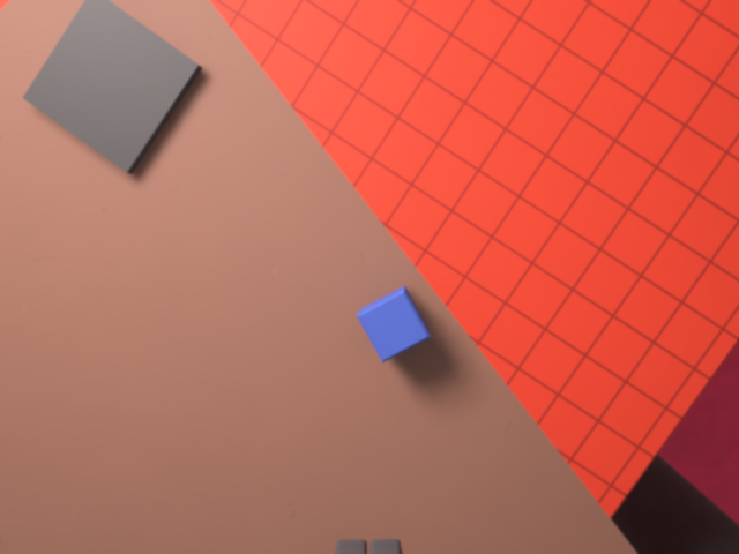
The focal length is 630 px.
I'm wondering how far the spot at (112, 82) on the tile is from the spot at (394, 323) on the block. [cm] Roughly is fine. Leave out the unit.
22

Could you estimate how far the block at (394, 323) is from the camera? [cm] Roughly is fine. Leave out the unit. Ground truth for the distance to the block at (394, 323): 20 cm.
20

